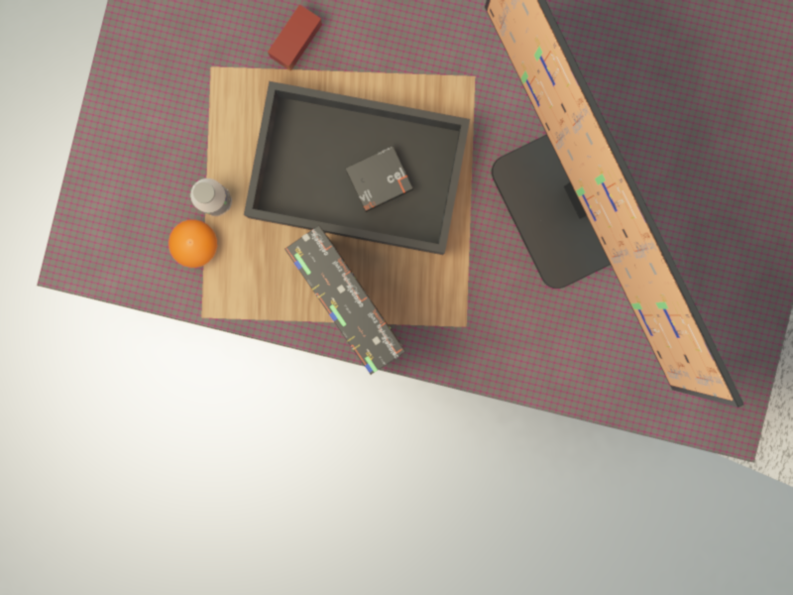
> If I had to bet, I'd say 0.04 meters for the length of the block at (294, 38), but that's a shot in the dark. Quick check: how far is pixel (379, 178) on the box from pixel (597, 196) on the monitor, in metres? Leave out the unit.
0.39
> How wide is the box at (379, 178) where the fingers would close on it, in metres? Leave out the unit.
0.08
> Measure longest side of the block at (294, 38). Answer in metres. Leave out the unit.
0.09
